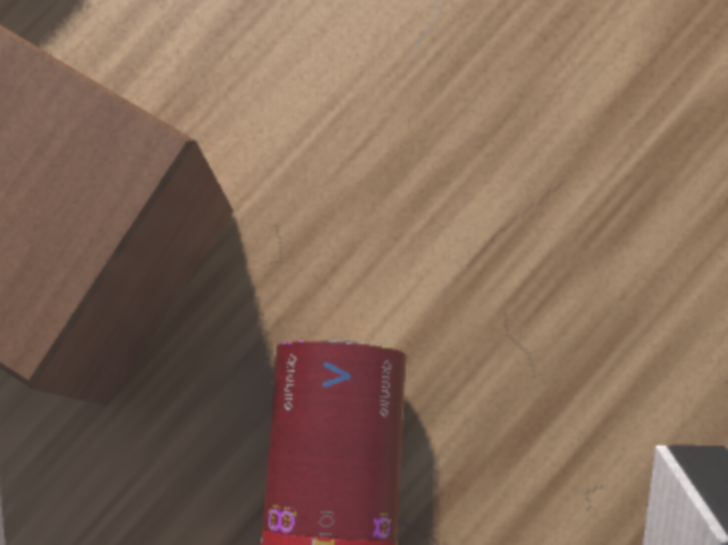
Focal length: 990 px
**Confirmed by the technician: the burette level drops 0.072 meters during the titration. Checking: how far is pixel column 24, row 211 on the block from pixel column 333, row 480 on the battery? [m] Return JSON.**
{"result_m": 0.072}

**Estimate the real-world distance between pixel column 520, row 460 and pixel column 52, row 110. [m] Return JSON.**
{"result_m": 0.115}

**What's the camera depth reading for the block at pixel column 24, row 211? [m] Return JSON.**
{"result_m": 0.166}

